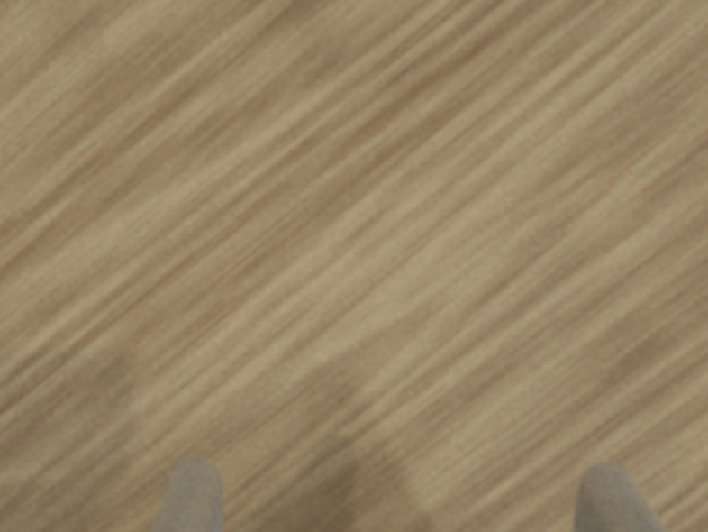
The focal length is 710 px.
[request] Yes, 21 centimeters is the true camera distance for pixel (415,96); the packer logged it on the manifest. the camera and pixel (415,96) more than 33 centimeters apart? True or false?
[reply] false
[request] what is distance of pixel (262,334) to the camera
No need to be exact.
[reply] roughly 21 centimeters
